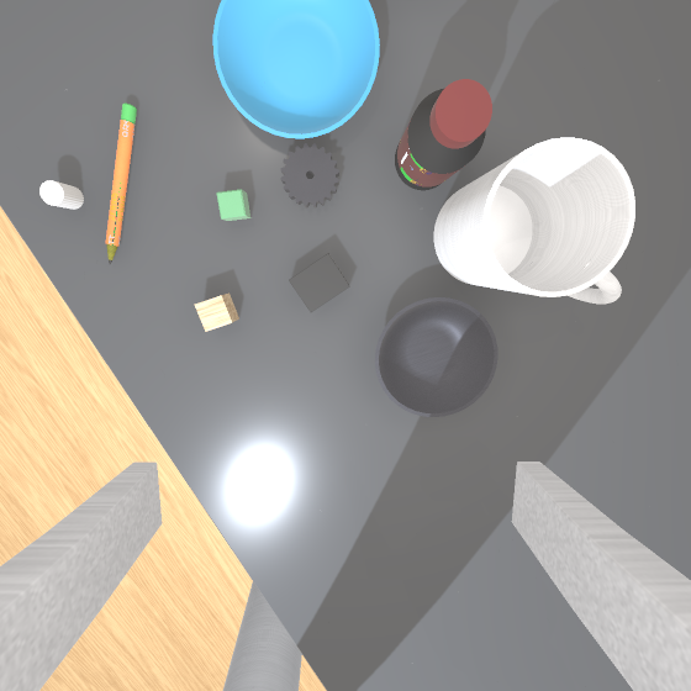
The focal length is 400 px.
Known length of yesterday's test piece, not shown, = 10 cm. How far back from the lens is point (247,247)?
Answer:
31.9 cm
